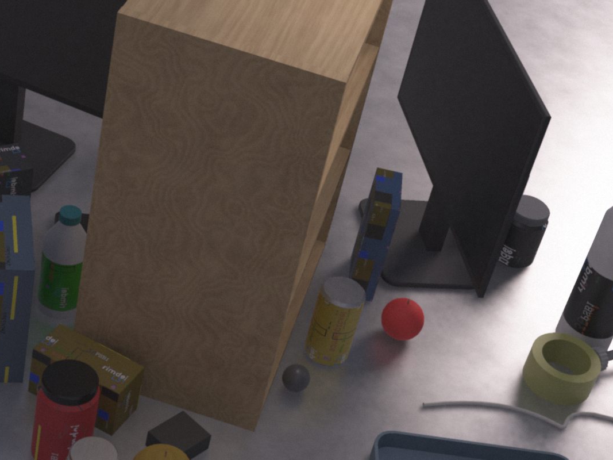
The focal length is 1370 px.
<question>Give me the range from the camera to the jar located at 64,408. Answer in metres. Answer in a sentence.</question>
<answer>Seen from the camera, the jar located at 64,408 lies at a depth of 1.66 m.</answer>
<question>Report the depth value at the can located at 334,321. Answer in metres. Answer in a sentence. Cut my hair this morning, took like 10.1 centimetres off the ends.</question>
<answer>The range from the camera to the can located at 334,321 is 1.93 m.</answer>
